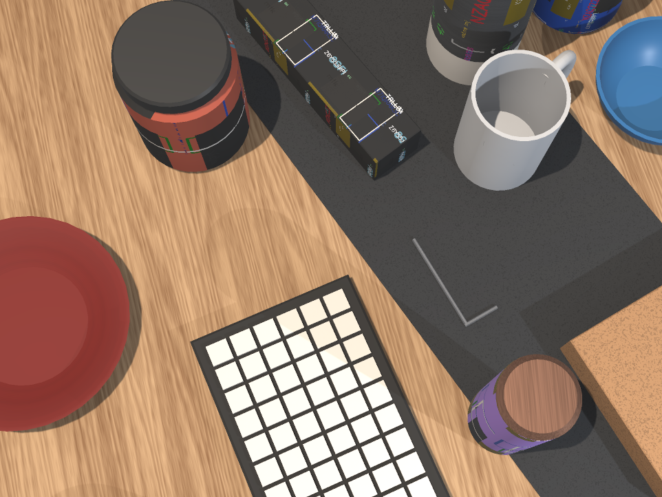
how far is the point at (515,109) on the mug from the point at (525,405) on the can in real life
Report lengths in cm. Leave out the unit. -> 28.2
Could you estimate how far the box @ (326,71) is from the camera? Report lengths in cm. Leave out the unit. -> 71.7
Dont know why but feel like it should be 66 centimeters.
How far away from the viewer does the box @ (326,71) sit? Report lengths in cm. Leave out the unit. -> 71.7
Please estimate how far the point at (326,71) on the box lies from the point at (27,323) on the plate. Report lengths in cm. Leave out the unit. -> 30
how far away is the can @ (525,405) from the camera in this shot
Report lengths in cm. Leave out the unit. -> 54.7
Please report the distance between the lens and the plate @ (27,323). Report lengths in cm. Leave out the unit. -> 69.7
